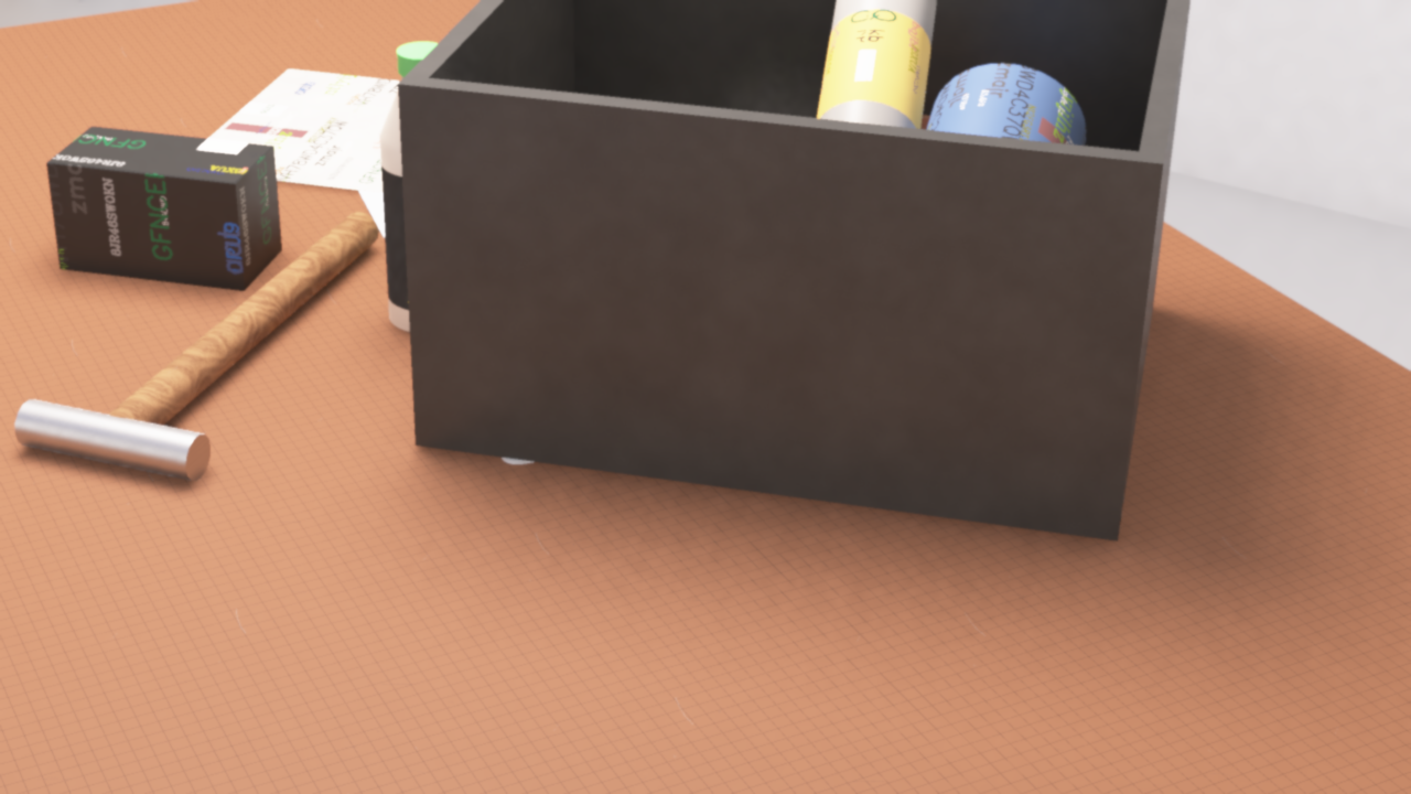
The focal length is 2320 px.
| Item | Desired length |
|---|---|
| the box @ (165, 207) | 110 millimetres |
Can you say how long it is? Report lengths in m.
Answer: 0.15
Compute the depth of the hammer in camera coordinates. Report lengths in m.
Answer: 1.36
